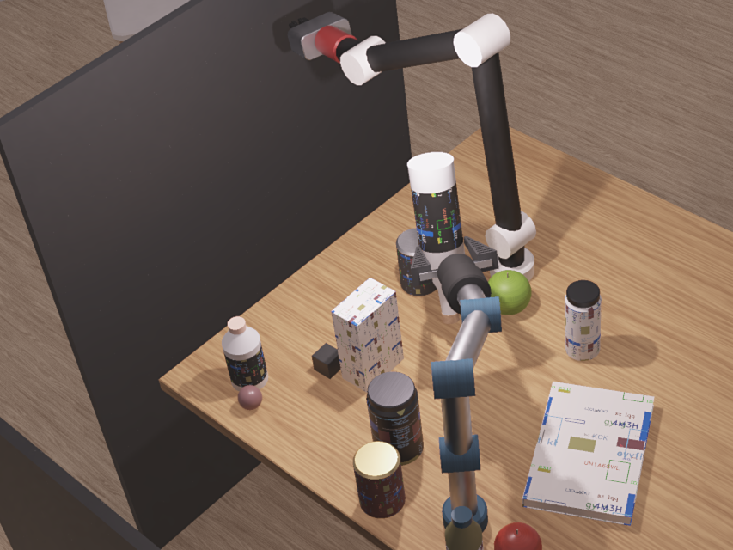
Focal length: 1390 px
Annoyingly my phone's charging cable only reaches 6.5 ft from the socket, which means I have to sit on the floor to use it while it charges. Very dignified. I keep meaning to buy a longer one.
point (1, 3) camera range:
16.1 ft
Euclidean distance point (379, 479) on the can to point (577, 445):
1.1 ft
